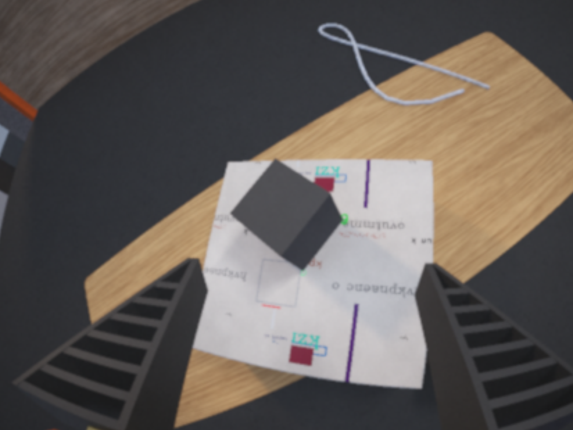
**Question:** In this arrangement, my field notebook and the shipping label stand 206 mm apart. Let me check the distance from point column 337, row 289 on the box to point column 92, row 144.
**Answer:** About 492 mm apart.

